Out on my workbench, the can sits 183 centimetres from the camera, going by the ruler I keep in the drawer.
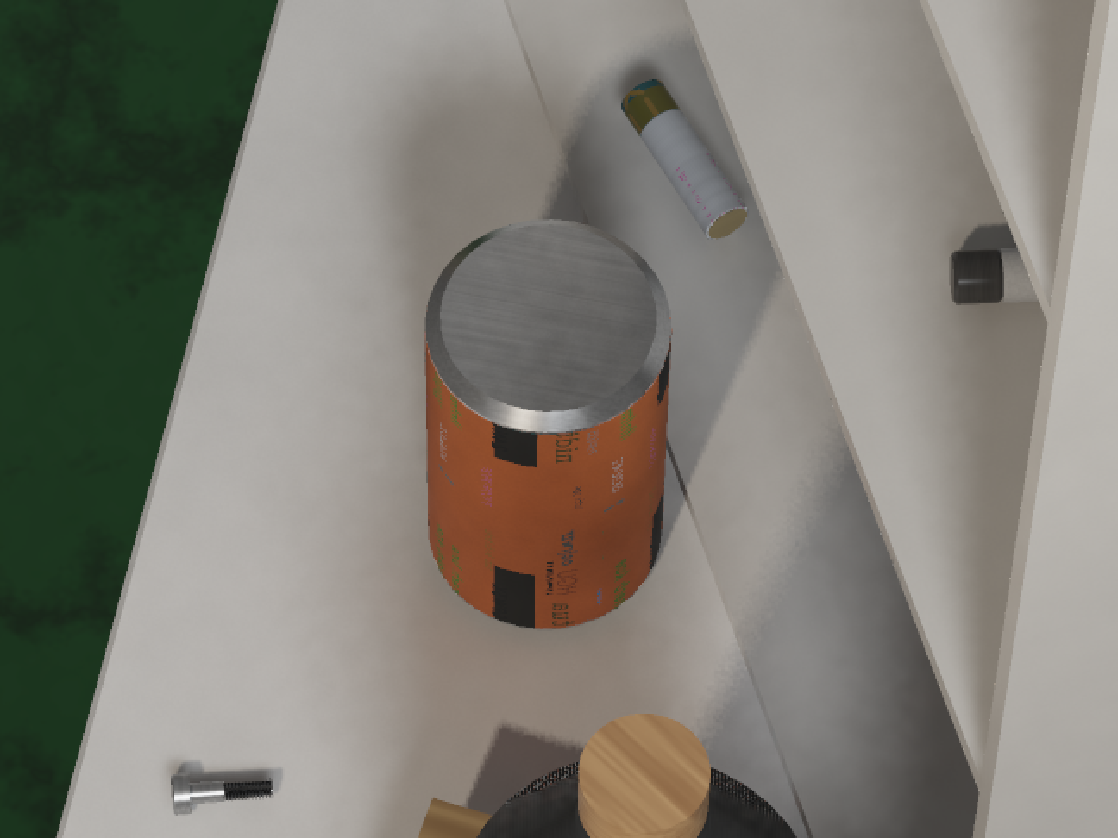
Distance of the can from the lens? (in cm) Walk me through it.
Distance: about 183.0 cm, as given
No estimate is needed, so the answer is 183.0 cm.
